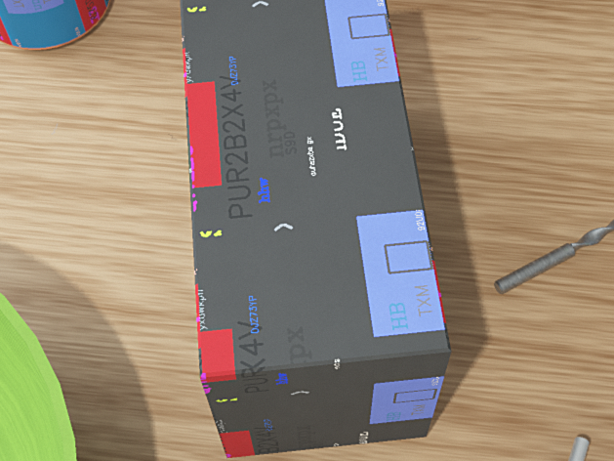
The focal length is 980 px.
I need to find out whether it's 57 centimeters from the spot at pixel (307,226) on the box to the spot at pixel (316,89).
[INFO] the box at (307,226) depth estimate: 25.9 centimeters
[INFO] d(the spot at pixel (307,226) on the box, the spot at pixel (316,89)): 4.5 centimeters
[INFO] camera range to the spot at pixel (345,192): 26.3 centimeters
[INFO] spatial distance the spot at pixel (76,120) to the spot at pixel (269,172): 12.7 centimeters
